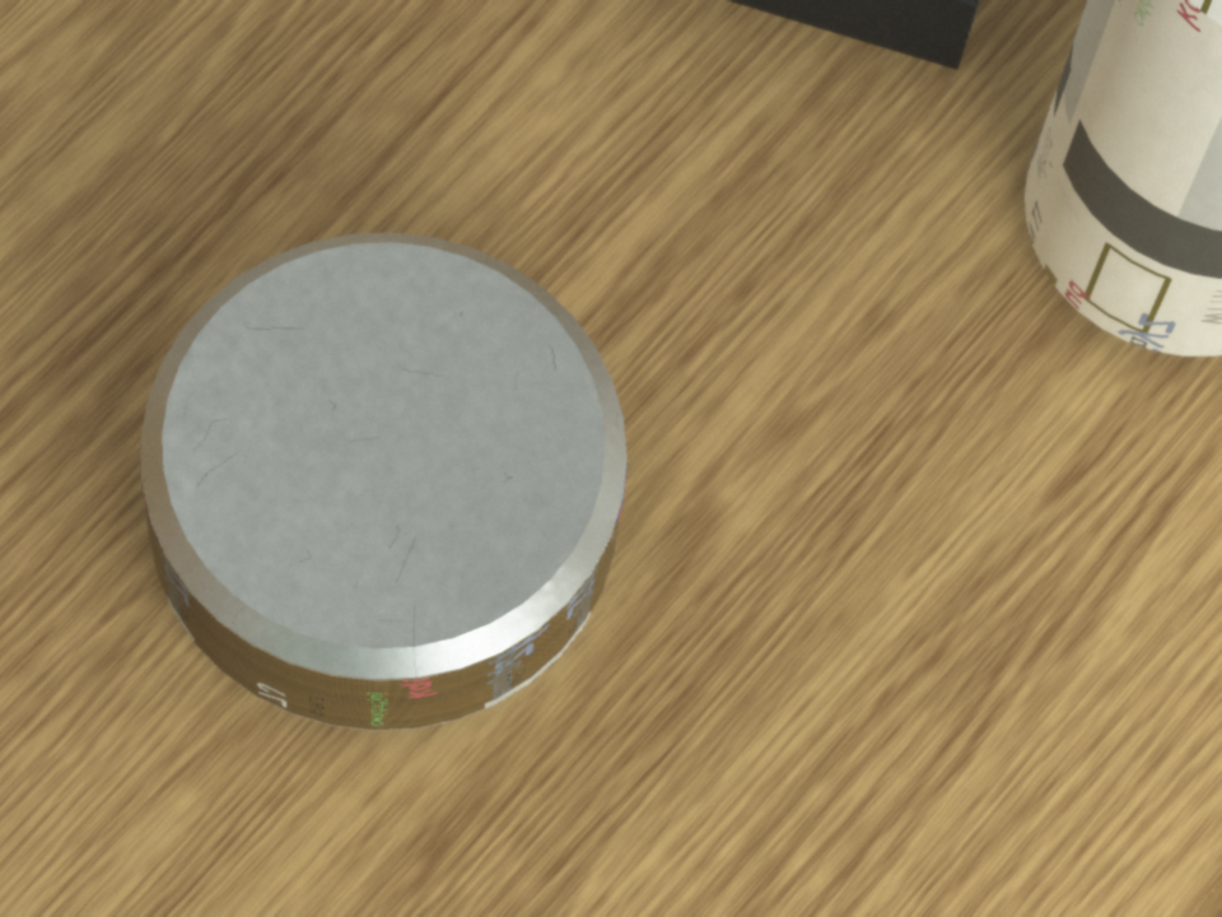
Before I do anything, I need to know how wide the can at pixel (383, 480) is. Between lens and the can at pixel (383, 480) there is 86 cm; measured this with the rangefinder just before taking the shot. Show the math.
Distance = 86.0 cm (from the question)
Edges: (143, 493), (625, 470)
Apparent span = √((625 − 143)² + (493 − 470)²) = 483 px
Focal length ≈ 3720 px
Real span = distance × apparent span ÷ focal length = 86.0 × 483 ÷ 3720 = 11.2 cm
